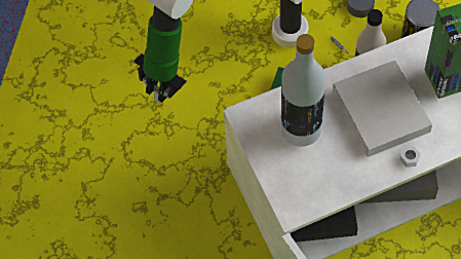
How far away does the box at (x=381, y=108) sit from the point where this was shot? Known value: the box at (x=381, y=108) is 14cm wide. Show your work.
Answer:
Real span ≈ 14.0 cm (as stated)
Edge pixels: (350, 124), (412, 91)
Apparent span = sqrt((412 - 350)^2 + (124 - 91)^2) = 70 px
Focal length ≈ 1180 px
Distance = focal length * real span / apparent span = 1180 * 14.0 / 70 = 236.0 cm
